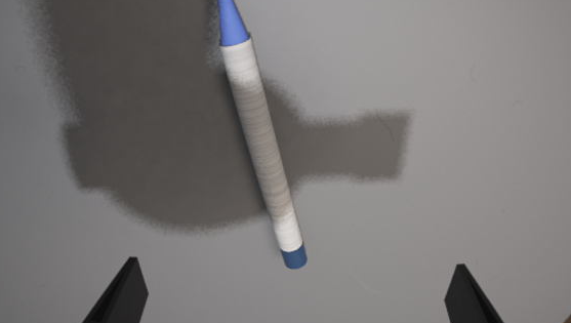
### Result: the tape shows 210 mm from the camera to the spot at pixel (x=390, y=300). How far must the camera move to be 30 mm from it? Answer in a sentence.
Going by the figure you gave, it's 180 mm.

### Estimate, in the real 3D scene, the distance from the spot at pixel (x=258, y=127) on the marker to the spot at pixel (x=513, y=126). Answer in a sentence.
A string stretched from the spot at pixel (x=258, y=127) on the marker to the spot at pixel (x=513, y=126) would measure 105 mm.

